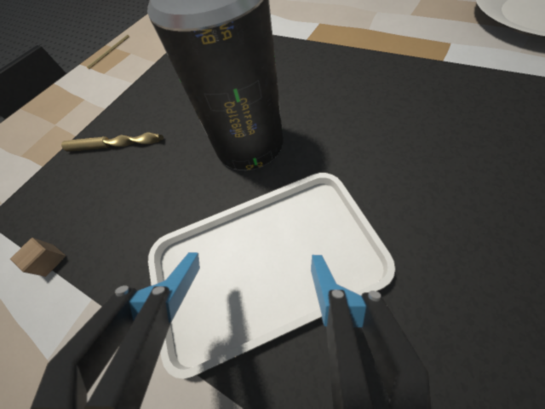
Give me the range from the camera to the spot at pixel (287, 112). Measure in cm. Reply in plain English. The camera sees the spot at pixel (287, 112) at a depth of 24.6 cm.
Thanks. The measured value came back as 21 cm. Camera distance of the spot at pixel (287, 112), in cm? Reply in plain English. Measured from the camera, the spot at pixel (287, 112) is 21 cm away.
